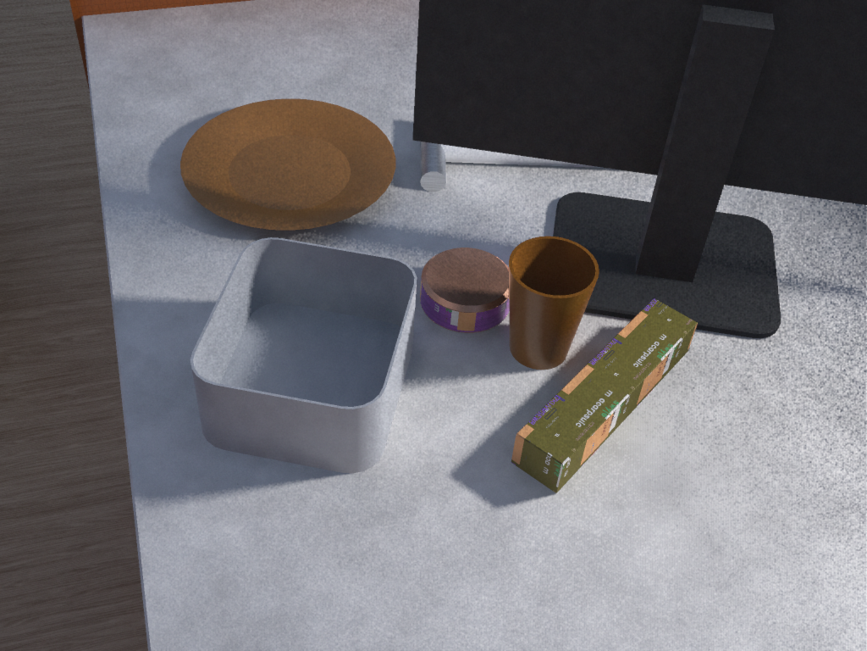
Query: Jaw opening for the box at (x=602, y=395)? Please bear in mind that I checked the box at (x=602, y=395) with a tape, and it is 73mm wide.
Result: The stated value is 73mm.
